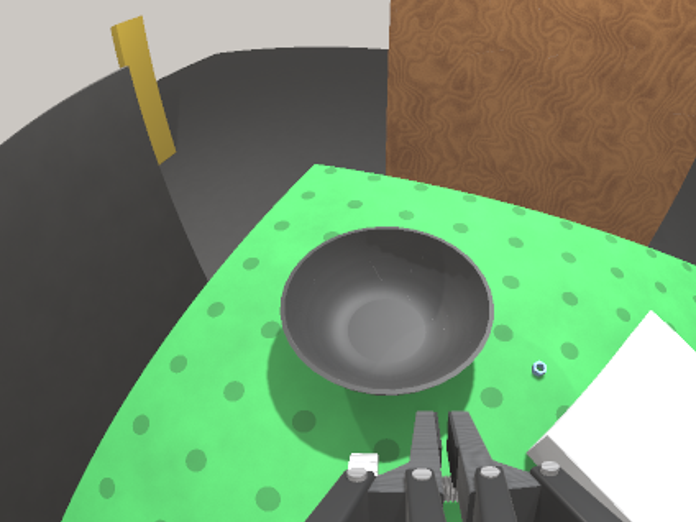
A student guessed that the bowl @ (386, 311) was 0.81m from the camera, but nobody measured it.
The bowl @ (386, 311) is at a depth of 0.266m.
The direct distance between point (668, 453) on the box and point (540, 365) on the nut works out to 0.113m.
